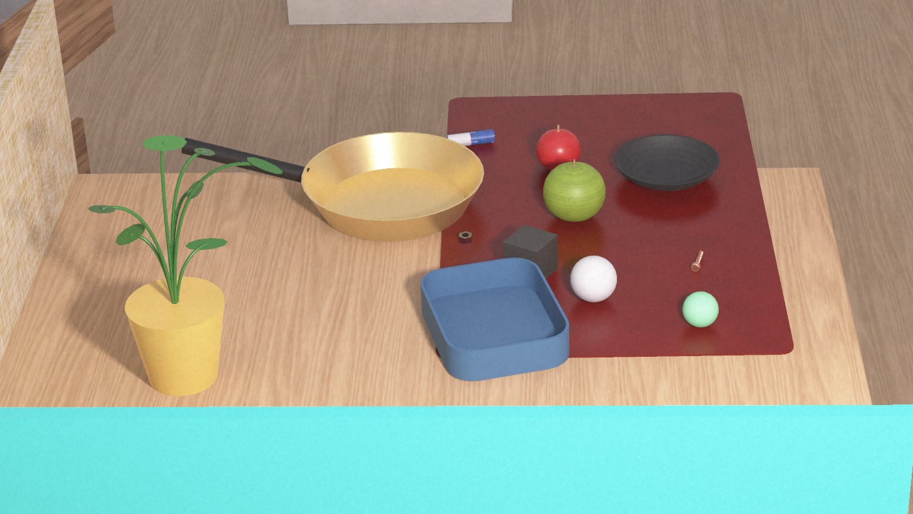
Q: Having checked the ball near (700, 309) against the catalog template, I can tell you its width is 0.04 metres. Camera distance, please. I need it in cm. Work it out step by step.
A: Real size ≈ 4.0 cm (from the question)
Edges: (683, 309), (718, 309)
Apparent size = 718 - 683 = 35 px
Focal length ≈ 2100 px
Distance = focal length * real size / apparent size = 2100 * 4.0 / 35 = 240.0 cm
